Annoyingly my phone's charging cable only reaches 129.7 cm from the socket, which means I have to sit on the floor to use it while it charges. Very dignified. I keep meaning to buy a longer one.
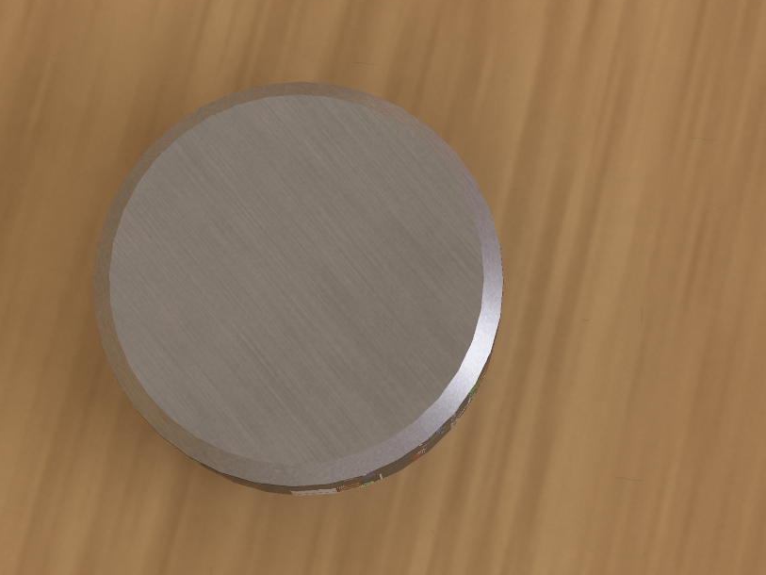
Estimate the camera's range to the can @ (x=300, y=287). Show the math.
Real size ≈ 8.5 cm
Opposite edges: (116, 194), (482, 378)
Size in pixels = √((482 - 116)² + (378 - 194)²) = 410 px
Focal length ≈ 1860 px
Depth = focal length · real size / size in pixels = 1860 · 8.5 / 410 = 38.6 cm
